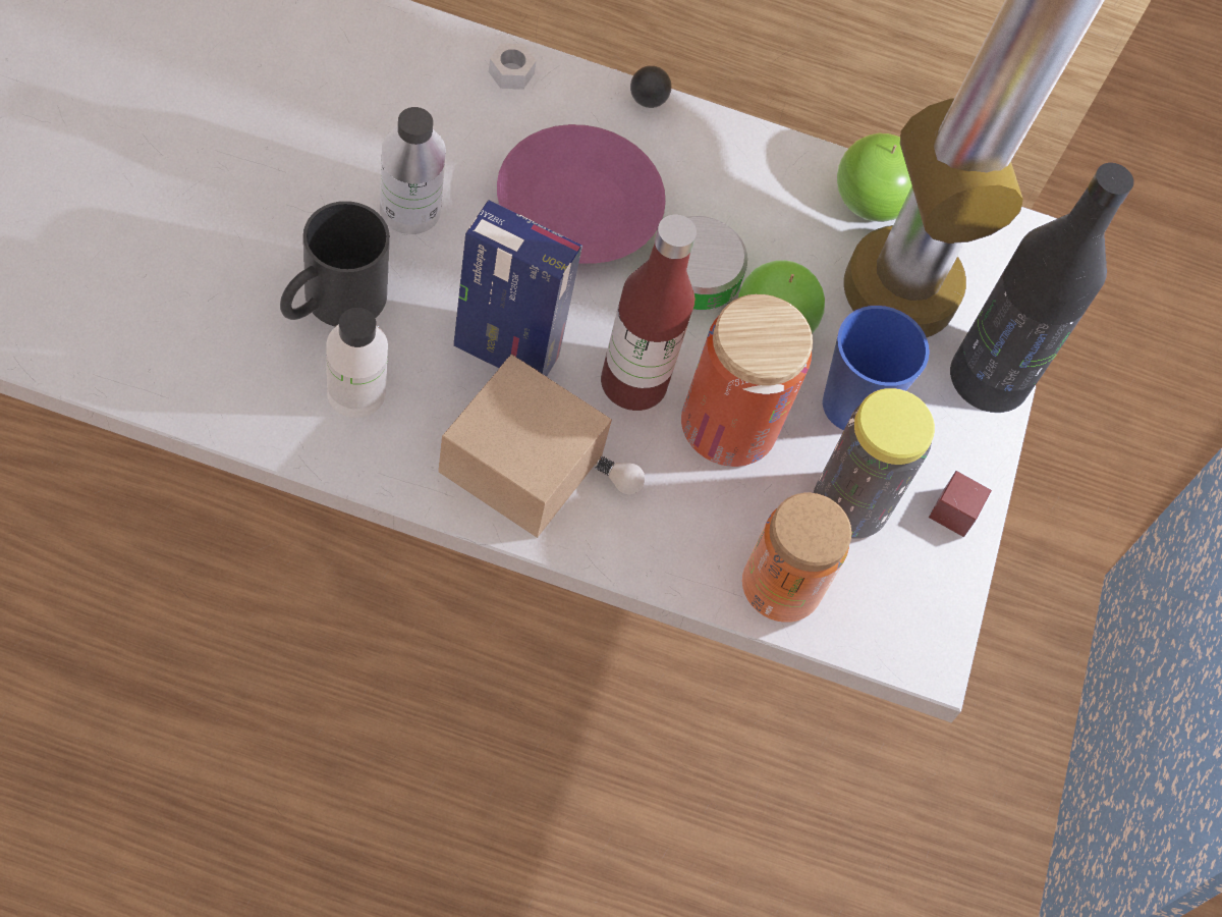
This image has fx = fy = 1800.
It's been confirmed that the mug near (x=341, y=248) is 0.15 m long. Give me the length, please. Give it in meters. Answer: 0.15 m.
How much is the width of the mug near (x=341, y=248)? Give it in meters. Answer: Approx. 0.1 m.
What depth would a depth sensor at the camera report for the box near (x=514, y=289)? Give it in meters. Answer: Approx. 2.03 m.
